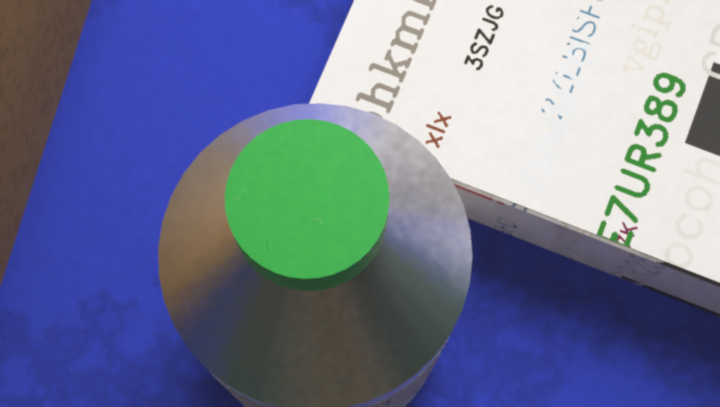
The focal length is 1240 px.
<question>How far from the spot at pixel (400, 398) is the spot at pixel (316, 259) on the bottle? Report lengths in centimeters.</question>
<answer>~10 centimetres</answer>
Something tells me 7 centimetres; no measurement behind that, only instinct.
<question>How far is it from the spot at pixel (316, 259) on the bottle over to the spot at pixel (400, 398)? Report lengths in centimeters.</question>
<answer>~10 centimetres</answer>
